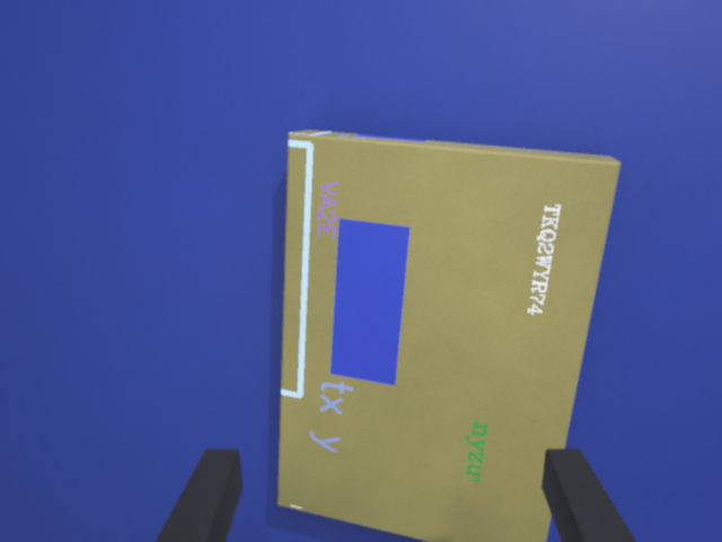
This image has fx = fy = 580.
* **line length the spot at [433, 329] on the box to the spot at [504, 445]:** 2 inches.
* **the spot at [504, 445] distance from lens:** 7 inches.
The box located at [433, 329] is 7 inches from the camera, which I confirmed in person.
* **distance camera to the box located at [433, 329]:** 7 inches.
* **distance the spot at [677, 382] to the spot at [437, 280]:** 3 inches.
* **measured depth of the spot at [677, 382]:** 7 inches.
